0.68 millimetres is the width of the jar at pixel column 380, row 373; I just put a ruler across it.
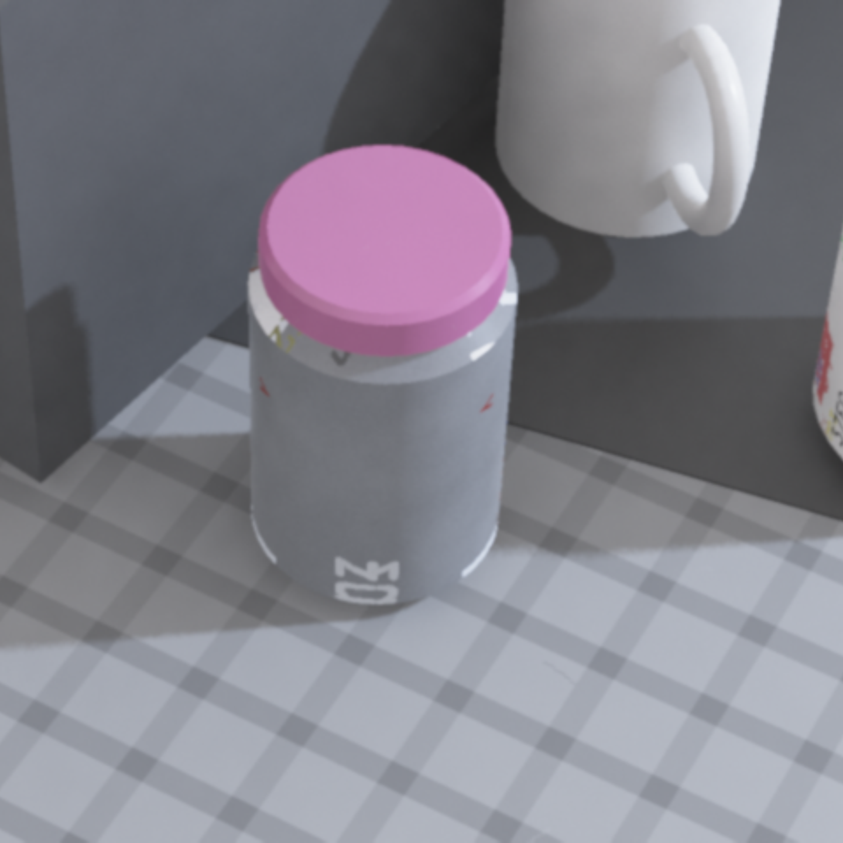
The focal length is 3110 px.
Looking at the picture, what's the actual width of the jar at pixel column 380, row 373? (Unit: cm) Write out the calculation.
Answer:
0.68 millimetres can't be right, so I'll go by the picture.
Distance from the camera ~ 77.9 cm
Opposite edges: (250, 374), (510, 374)
Apparent span = 510 - 250 = 260 px
Actual span = distance from the camera * apparent span / focal length = 77.9 * 260 / 3110 = 6.5 cm
